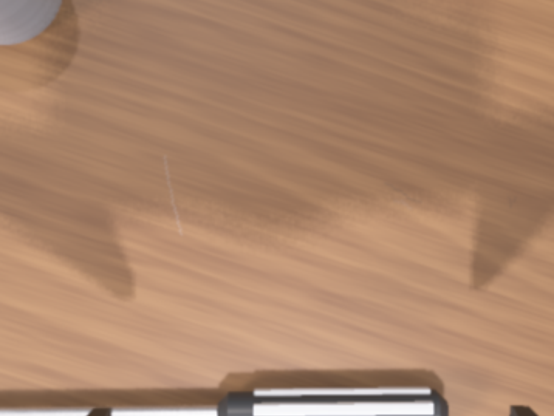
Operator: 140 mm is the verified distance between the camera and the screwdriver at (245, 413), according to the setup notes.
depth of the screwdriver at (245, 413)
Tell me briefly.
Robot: From what you told me, 140 mm.
